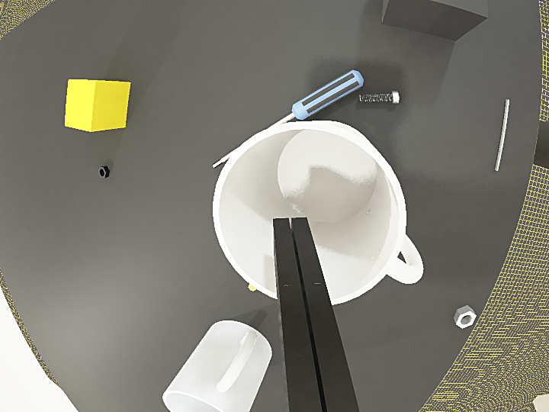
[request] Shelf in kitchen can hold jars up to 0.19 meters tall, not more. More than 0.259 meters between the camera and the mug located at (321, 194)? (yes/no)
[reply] No.
